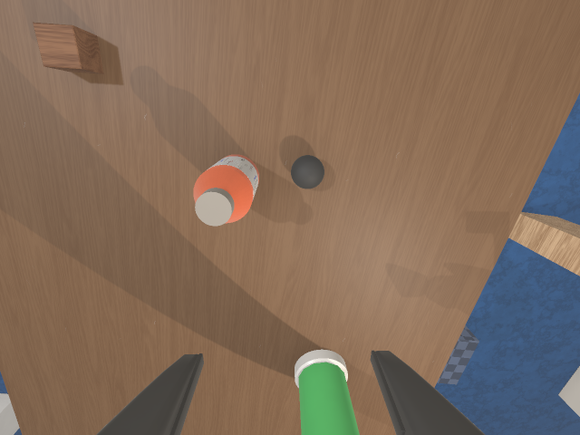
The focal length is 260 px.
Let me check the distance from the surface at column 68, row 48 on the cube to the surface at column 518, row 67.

46.9 cm

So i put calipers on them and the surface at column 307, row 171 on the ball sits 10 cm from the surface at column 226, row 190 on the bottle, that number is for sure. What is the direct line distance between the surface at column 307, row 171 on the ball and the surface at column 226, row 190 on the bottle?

10 cm

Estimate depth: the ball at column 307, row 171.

28.3 cm

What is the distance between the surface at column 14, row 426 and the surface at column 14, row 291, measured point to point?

228.4 cm

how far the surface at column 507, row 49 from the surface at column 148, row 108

39.3 cm

